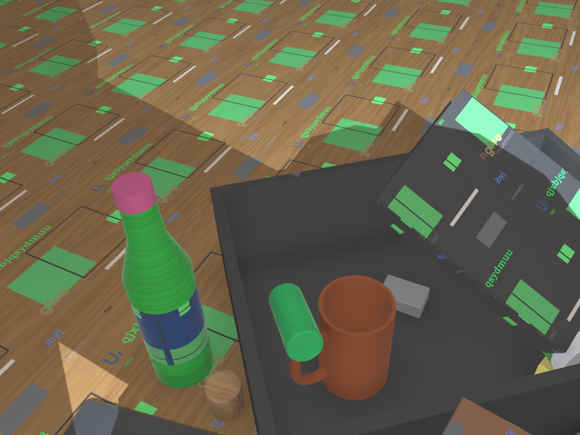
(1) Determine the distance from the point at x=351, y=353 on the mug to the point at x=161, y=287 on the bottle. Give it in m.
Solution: 0.169 m
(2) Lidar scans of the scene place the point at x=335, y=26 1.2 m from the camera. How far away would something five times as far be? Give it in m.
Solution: 6 m
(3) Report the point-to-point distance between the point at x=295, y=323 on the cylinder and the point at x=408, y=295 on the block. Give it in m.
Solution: 0.193 m
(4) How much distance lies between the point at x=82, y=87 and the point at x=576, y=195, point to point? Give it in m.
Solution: 0.88 m
